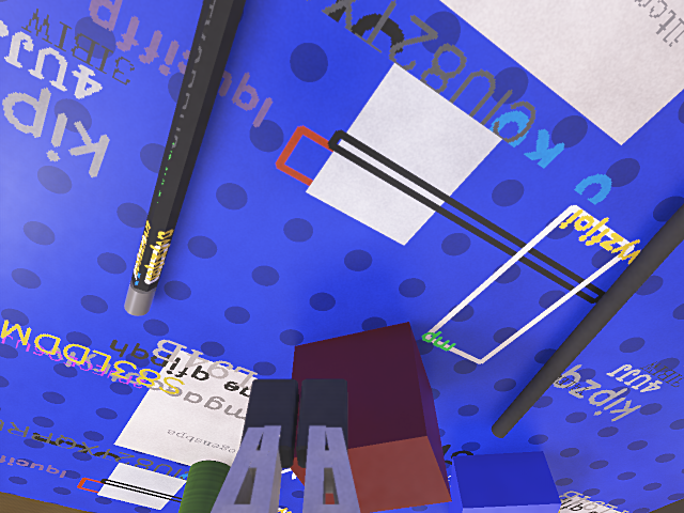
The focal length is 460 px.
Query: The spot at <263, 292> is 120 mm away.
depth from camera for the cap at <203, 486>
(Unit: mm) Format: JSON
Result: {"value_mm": 167}
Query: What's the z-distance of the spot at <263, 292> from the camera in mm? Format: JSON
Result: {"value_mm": 120}
